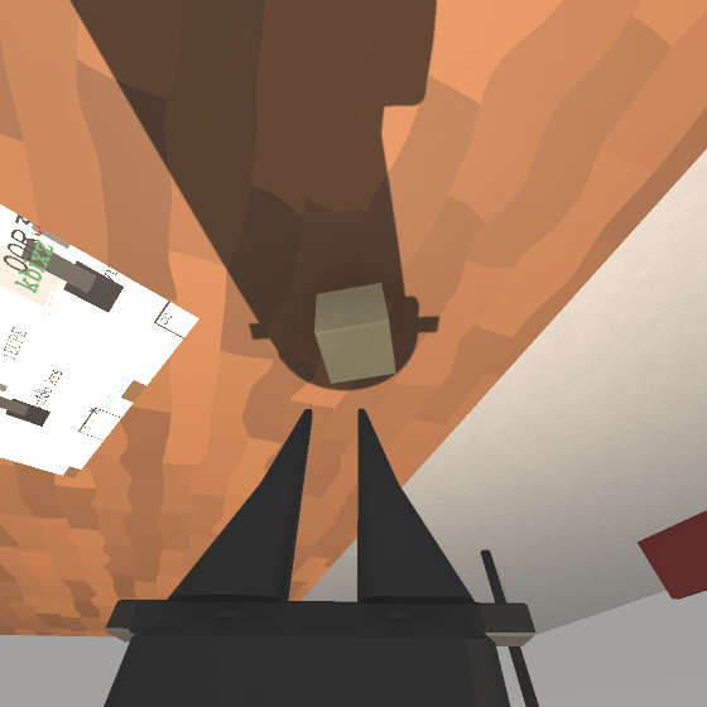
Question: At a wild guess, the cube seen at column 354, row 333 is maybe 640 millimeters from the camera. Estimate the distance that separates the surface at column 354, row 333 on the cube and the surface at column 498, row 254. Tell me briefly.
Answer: 82 millimeters or so.

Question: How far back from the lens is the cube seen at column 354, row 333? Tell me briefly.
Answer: 156 millimeters.

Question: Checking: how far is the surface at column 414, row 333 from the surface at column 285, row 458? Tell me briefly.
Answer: It's about 116 millimeters.

